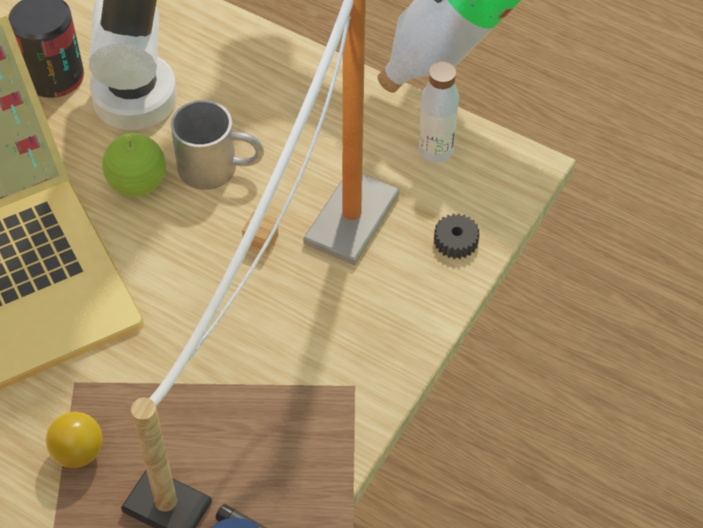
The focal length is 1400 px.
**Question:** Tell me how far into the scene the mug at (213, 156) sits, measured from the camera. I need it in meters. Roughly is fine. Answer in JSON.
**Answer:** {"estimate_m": 1.6}

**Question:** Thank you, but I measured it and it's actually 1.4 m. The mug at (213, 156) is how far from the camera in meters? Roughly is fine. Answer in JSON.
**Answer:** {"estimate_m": 1.4}

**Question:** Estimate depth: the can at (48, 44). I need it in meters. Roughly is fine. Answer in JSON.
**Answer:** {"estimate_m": 1.4}

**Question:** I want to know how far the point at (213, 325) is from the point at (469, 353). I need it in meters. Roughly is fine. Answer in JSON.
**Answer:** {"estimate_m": 0.8}

